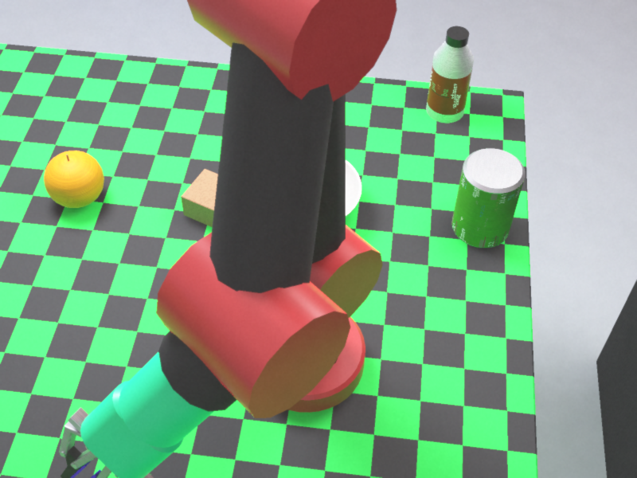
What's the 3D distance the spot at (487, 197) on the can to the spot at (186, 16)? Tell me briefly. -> Estimated: 175.7 centimetres.
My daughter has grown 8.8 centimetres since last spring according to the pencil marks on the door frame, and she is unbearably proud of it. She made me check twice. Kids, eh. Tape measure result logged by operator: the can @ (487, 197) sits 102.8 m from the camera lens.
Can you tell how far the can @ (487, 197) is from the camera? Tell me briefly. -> Roughly 102.8 centimetres. The 102.8 m figure must have the wrong number or unit.
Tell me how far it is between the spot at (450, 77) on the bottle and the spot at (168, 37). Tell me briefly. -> ~149.7 centimetres
